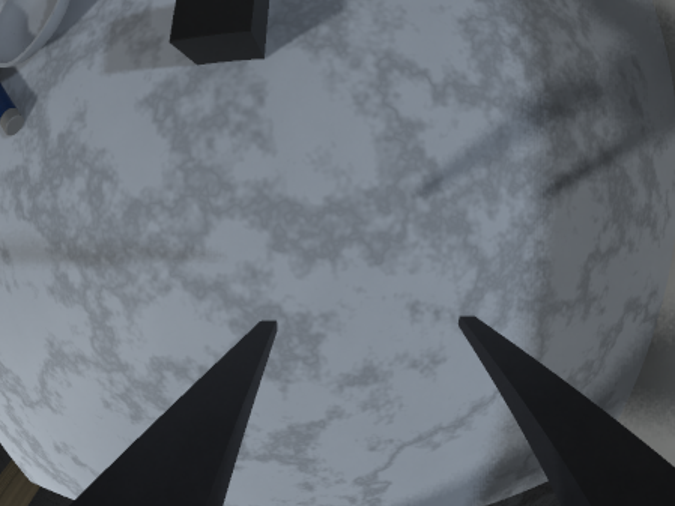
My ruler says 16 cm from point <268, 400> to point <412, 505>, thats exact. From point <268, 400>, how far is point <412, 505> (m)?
0.16
